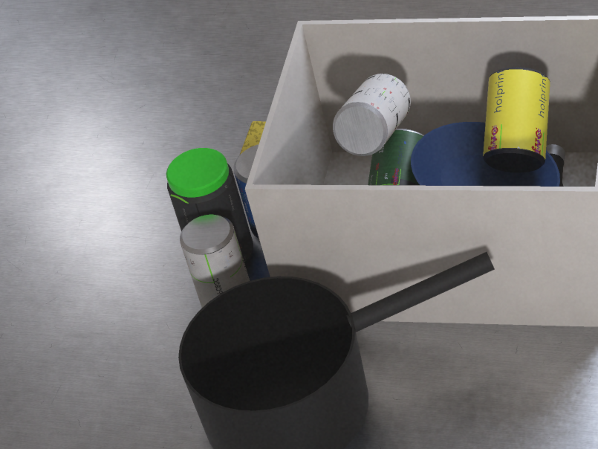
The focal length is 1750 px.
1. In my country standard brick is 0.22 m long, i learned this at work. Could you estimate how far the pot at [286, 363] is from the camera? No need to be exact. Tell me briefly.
Roughly 2.1 m.
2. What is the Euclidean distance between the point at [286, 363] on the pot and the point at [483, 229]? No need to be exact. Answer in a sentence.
My estimate is 0.3 m.
